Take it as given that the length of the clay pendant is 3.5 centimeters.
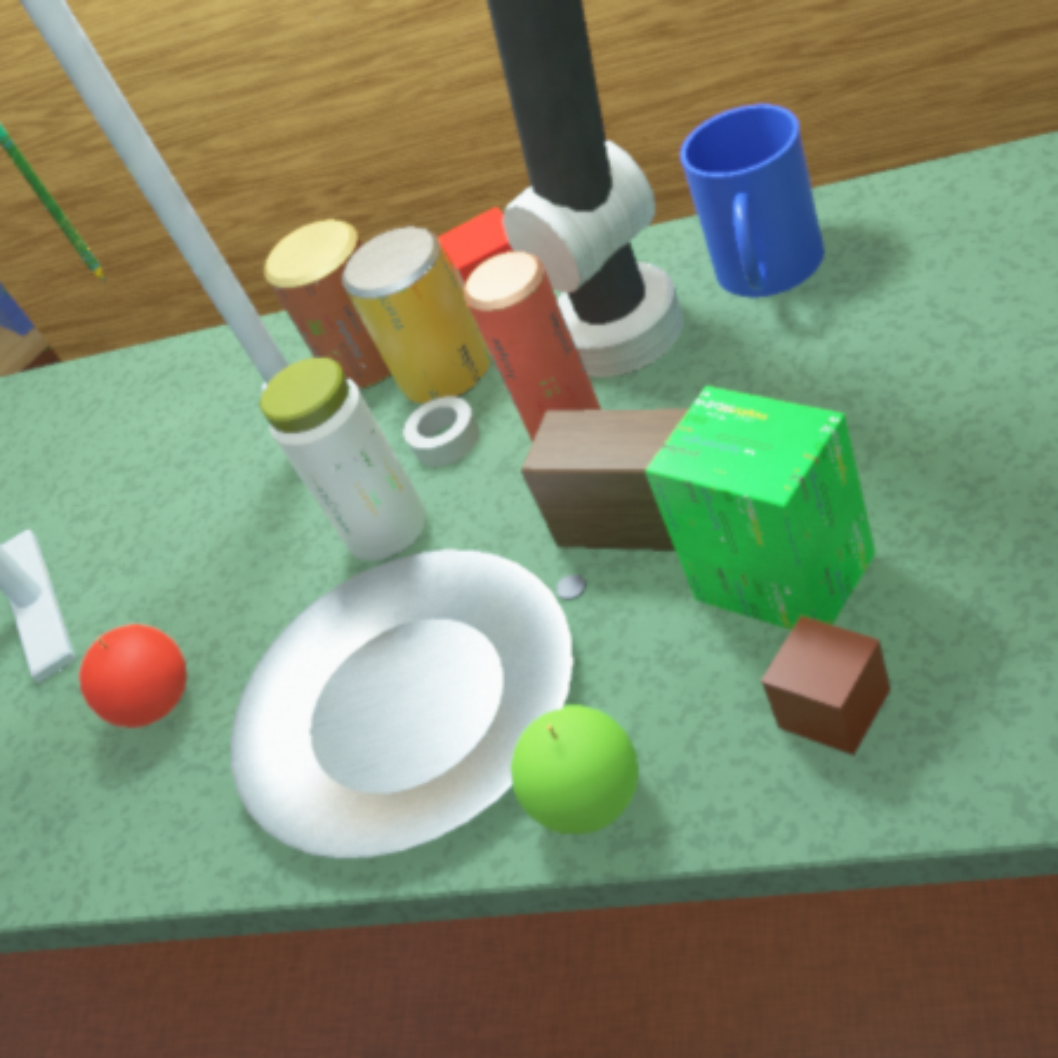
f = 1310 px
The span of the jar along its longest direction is 14 centimeters.
